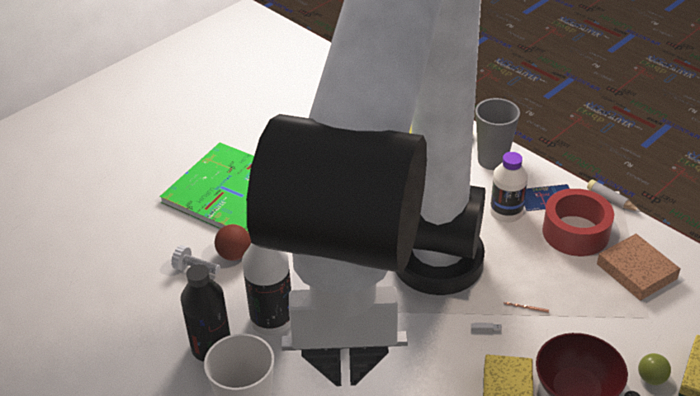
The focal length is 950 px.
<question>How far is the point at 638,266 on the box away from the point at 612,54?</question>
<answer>2.122 m.</answer>
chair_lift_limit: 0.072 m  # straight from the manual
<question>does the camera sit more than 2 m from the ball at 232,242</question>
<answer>No.</answer>
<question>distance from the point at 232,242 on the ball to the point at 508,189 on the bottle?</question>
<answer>0.437 m.</answer>
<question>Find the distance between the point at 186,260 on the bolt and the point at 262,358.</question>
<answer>0.269 m.</answer>
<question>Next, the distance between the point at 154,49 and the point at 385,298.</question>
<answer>1.265 m.</answer>
